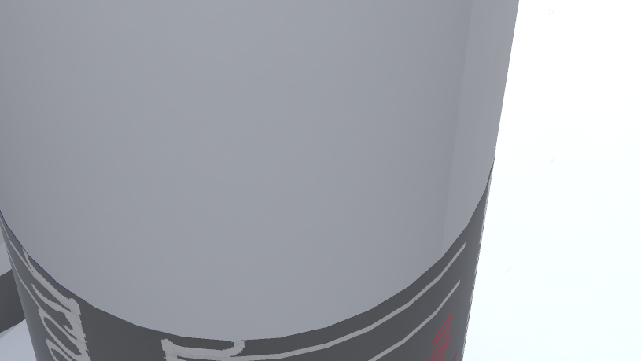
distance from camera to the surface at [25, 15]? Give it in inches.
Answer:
8.8
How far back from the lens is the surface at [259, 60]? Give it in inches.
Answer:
8.7
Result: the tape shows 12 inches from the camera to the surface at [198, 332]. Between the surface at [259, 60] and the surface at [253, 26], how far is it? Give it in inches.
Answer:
0.3
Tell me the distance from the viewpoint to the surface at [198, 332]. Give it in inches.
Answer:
12
